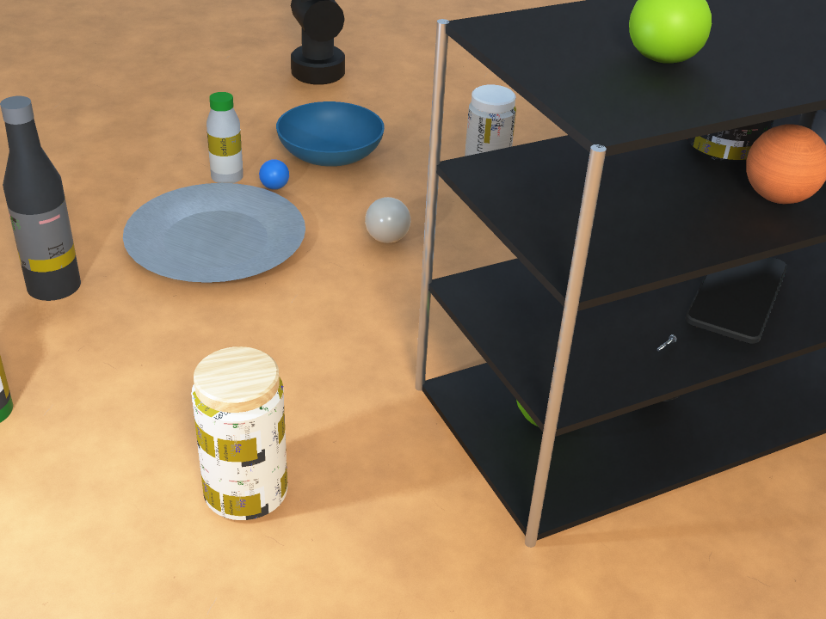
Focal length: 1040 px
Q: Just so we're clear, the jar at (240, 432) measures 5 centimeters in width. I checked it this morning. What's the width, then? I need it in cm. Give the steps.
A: Physical size = 5.0 cm (as stated)
No estimate is needed, so the answer is 5.0 cm.
